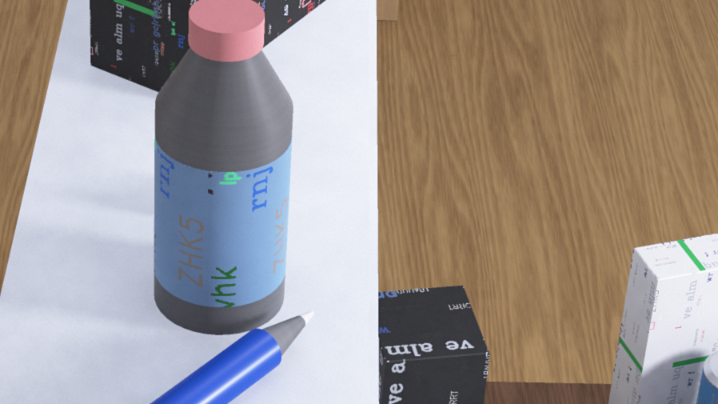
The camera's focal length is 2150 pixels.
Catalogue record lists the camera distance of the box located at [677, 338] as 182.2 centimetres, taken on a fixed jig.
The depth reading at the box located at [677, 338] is 182.2 centimetres.
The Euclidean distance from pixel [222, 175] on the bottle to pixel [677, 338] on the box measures 88.8 centimetres.
